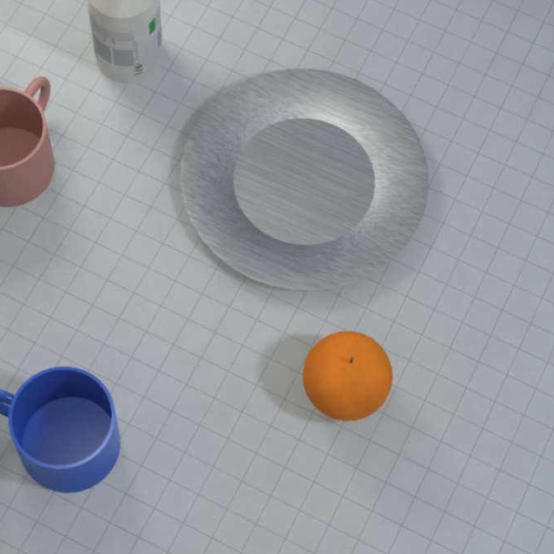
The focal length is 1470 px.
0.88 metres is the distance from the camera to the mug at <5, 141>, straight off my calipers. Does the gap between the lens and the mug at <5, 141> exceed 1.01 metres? No.
